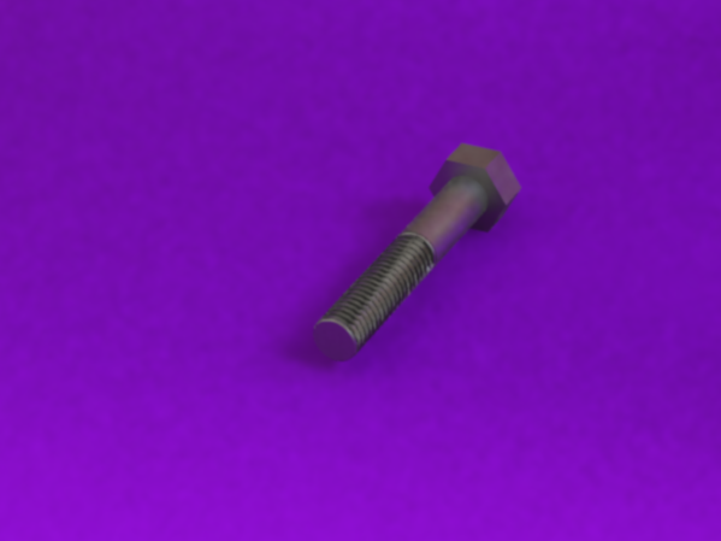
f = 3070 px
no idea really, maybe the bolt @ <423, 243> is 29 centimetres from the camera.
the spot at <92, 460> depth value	46 centimetres
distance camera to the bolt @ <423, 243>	49 centimetres
